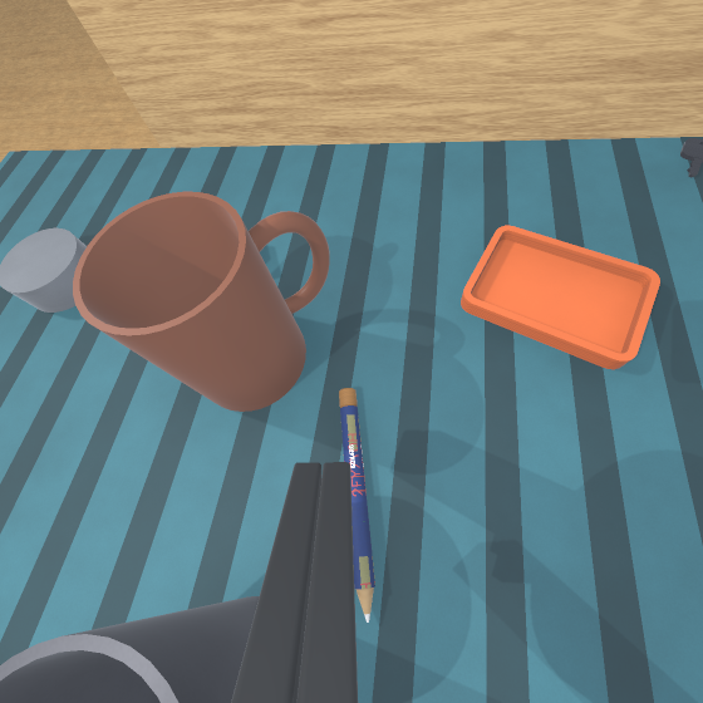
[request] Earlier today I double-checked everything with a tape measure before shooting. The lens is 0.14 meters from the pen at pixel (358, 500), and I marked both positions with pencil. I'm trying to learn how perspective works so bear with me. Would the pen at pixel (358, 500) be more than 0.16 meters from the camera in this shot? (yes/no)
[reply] no
